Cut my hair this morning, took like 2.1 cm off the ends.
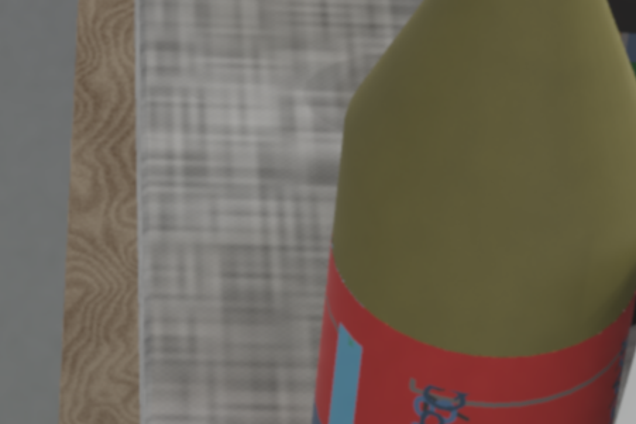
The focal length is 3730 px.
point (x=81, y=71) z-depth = 172 cm
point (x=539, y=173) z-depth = 86 cm
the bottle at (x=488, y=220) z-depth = 86 cm
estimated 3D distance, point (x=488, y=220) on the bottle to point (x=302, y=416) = 23 cm
